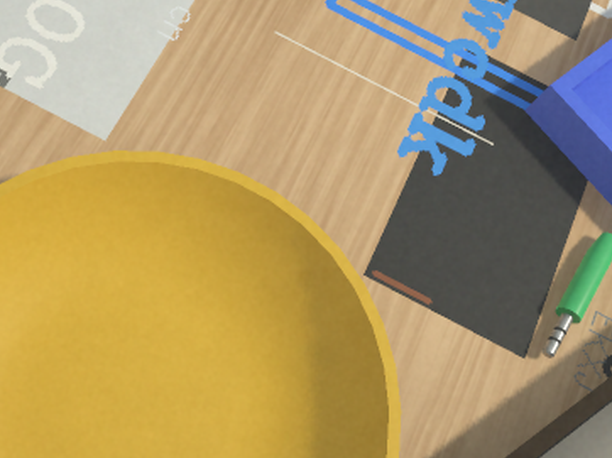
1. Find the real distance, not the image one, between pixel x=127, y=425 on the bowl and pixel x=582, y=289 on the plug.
about 13.2 cm
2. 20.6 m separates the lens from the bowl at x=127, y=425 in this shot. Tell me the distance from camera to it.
It looks closer to 20.6 cm, so I'd double-check that 20.6 m.
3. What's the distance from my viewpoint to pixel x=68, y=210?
about 20.9 cm
